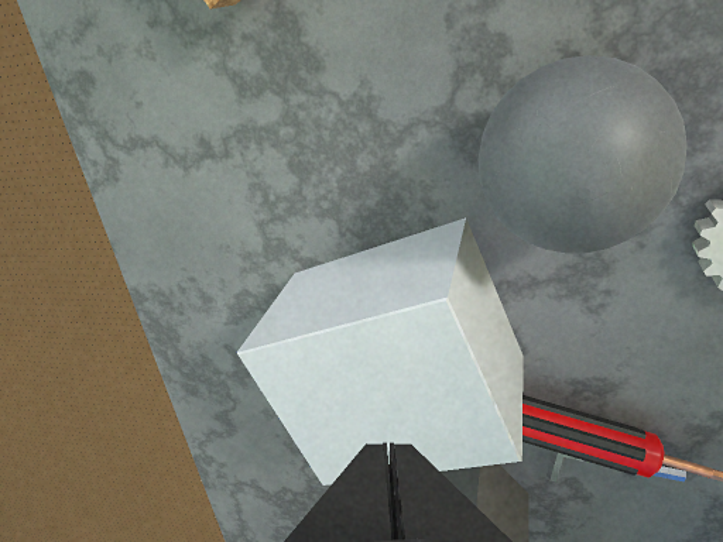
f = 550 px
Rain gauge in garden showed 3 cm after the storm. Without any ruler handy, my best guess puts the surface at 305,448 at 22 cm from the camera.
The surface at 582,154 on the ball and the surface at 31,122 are 142 cm apart.
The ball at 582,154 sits 16 cm from the camera.
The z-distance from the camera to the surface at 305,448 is 25 cm.
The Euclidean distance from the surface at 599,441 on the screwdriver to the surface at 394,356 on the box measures 13 cm.
